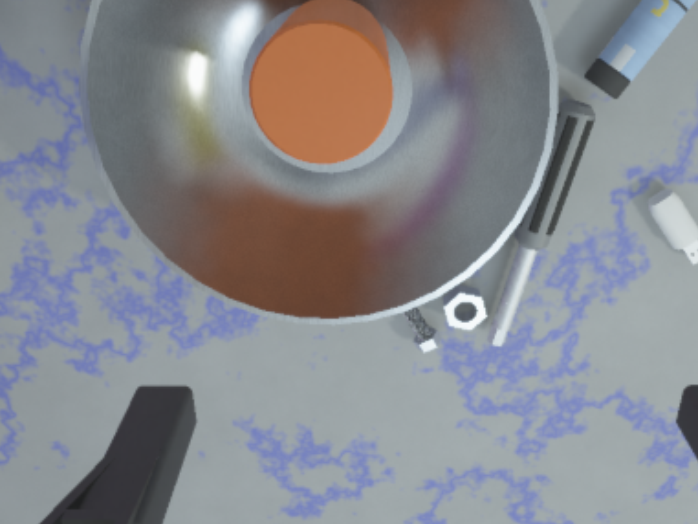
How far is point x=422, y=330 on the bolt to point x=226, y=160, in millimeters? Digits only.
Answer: 130
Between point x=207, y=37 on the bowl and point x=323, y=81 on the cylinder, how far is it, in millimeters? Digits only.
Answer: 93
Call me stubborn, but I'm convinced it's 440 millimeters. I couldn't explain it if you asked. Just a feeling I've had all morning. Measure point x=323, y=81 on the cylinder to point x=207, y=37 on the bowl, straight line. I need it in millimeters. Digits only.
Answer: 93
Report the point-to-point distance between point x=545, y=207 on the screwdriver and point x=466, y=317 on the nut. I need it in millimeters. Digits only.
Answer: 74
